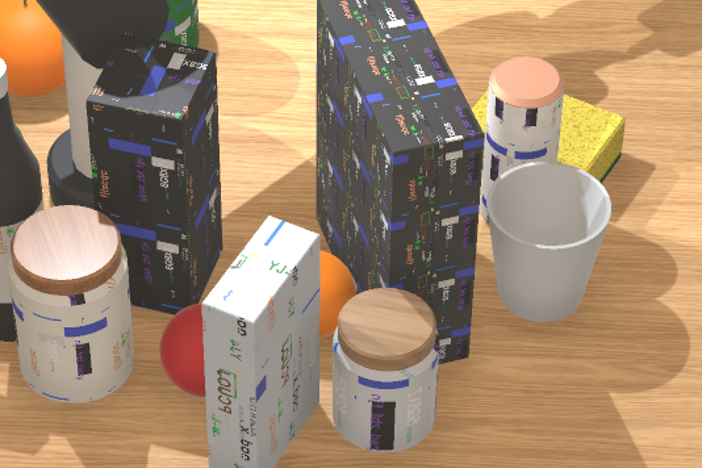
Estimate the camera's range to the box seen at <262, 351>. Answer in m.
1.59 m
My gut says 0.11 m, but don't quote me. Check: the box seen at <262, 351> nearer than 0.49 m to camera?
no
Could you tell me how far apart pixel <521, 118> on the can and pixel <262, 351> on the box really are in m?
0.29 m
